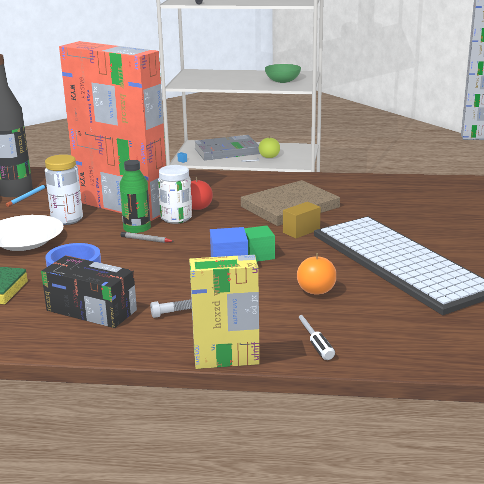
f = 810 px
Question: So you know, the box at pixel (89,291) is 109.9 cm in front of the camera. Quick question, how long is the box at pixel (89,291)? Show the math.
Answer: Distance from the camera = 109.9 cm (as stated)
Edge pixels: (43, 281), (135, 301)
Span in the image = sqrt((135 - 43)^2 + (301 - 281)^2) = 94 px
Actual span = distance from the camera * span in the image / focal length = 109.9 * 94 / 810 = 12.8 cm
